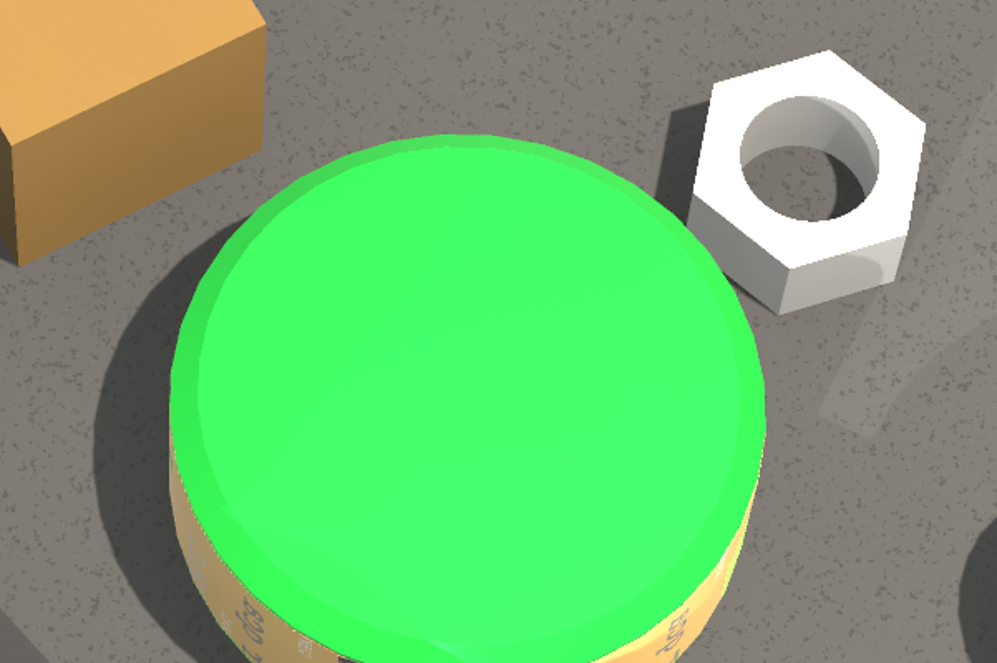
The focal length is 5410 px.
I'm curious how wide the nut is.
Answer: 1.3 in.
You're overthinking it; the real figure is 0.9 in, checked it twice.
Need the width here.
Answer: 0.9 in.
